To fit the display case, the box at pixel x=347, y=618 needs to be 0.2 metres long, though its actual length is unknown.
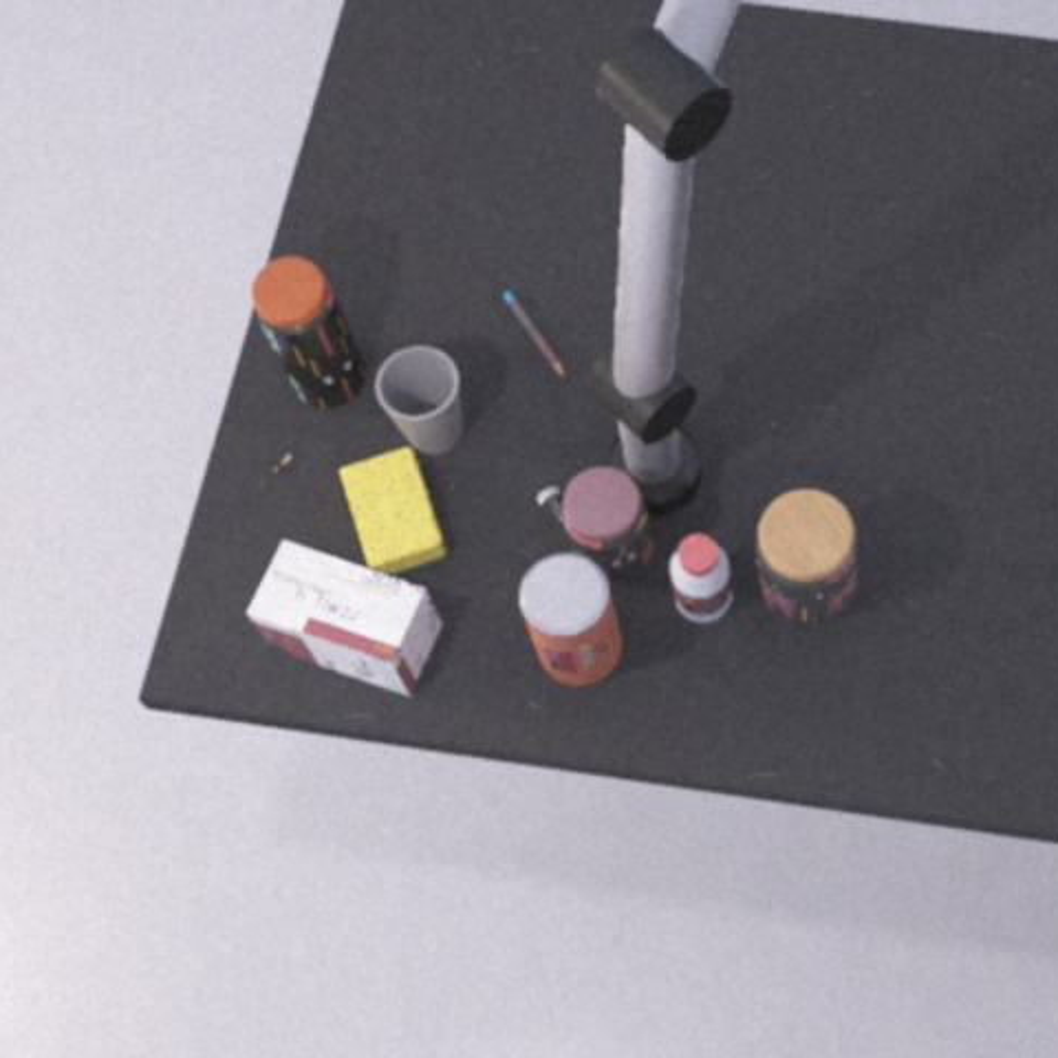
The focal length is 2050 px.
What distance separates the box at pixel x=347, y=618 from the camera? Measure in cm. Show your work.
Actual span ≈ 13.6 cm
Edge pixels: (261, 588), (430, 647)
Apparent span = √((430 − 261)² + (647 − 588)²) = 179 px
Distance from the camera = focal length × actual span ÷ apparent span = 2050 × 13.6 ÷ 179 = 155.8 cm
